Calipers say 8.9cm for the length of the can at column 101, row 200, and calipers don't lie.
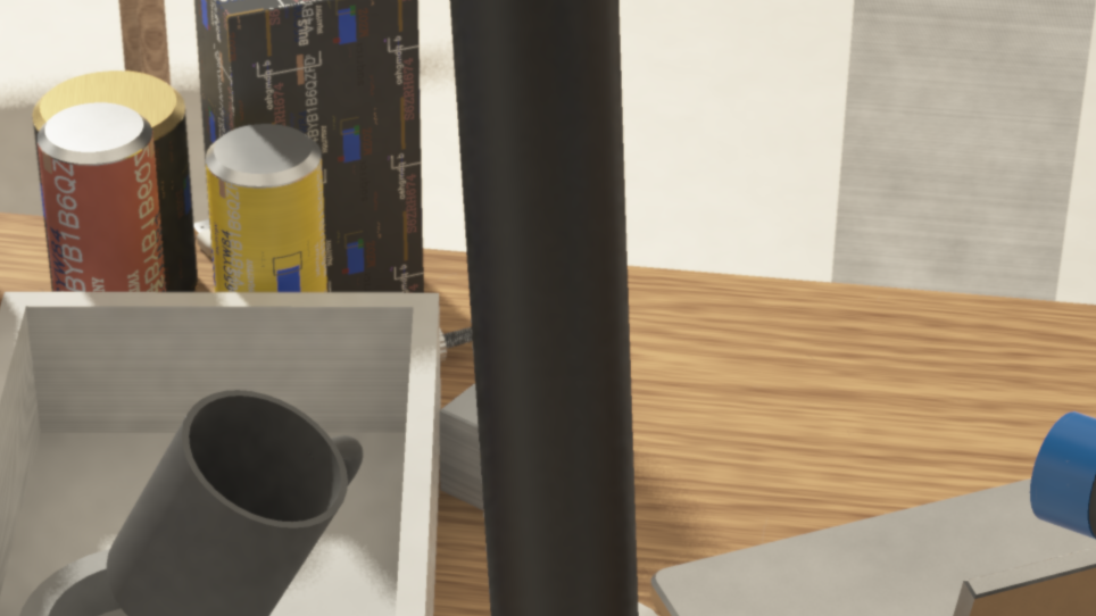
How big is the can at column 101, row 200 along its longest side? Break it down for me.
Actual size = 8.9 cm (as stated)
Answer: 8.9 cm
